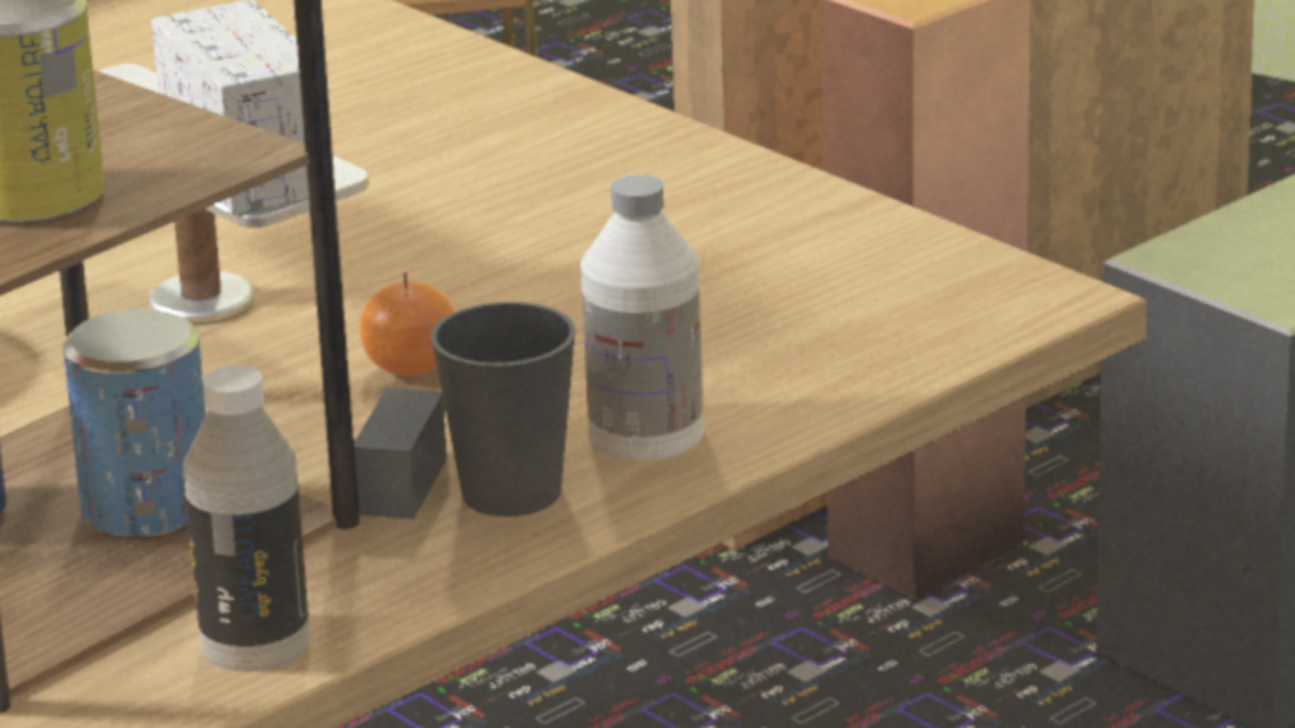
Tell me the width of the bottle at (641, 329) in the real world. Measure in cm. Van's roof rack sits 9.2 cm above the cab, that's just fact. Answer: 7 cm
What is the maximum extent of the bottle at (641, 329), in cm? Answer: 17 cm
